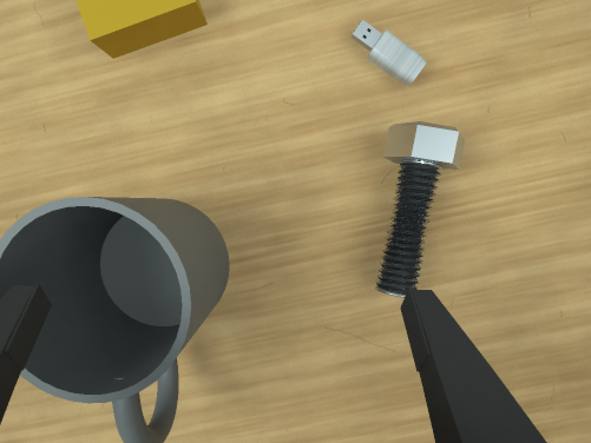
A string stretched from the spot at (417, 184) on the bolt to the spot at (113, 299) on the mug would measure 16 cm.
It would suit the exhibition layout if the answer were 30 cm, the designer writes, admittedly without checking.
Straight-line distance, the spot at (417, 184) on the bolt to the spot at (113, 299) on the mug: 16 cm.
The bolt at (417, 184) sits 19 cm from the camera.
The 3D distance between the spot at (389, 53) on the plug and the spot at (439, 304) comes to 13 cm.
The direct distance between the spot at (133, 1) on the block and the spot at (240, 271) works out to 13 cm.
